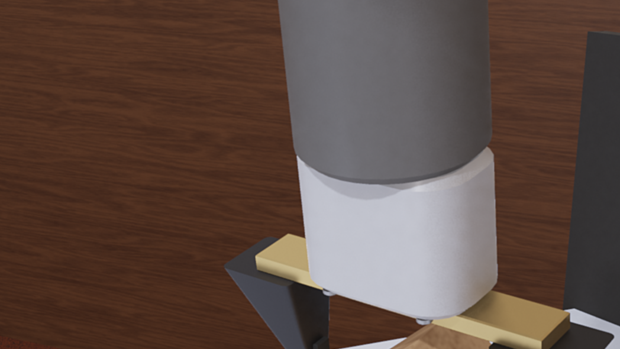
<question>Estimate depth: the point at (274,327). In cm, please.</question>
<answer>40.6 cm</answer>
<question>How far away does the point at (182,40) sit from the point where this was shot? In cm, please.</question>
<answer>312.1 cm</answer>
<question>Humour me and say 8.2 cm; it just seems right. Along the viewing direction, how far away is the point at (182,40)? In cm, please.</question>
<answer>312.1 cm</answer>
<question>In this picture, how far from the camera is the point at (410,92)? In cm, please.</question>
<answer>31.7 cm</answer>
